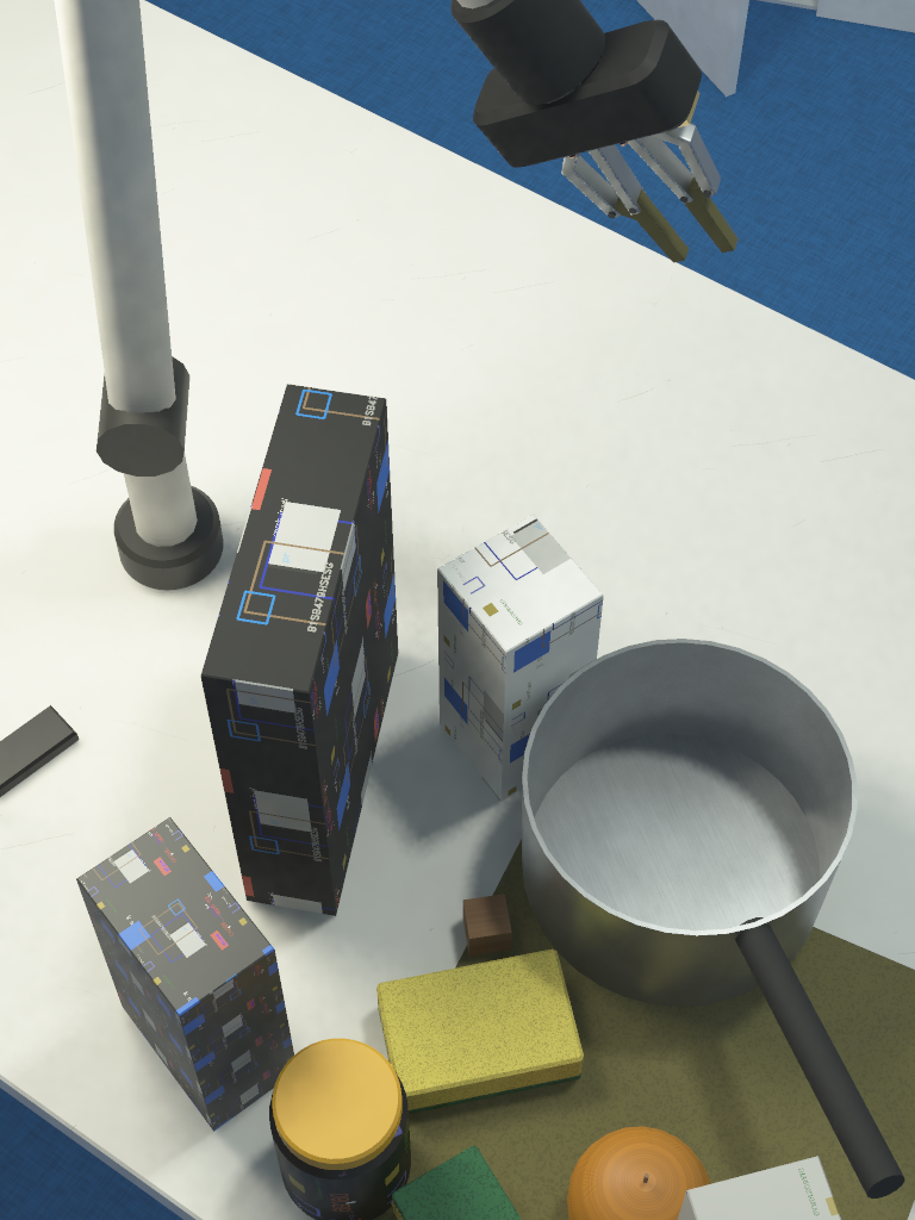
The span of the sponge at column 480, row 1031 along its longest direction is 11.3 cm.
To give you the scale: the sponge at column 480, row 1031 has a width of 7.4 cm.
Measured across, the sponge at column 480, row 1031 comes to 7.4 cm.
